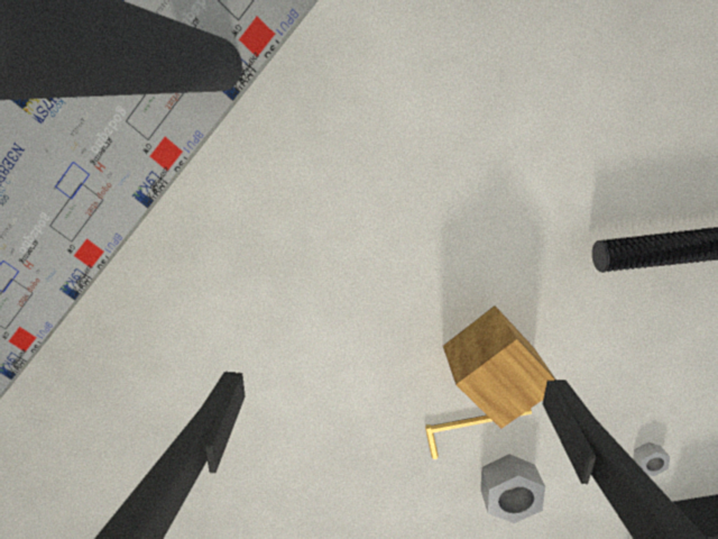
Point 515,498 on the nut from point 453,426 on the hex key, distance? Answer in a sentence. My estimate is 6.6 centimeters.
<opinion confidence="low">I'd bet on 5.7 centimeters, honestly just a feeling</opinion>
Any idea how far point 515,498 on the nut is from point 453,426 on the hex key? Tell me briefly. Approximately 6.6 centimeters.
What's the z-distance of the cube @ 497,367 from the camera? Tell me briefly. Roughly 21.5 centimeters.
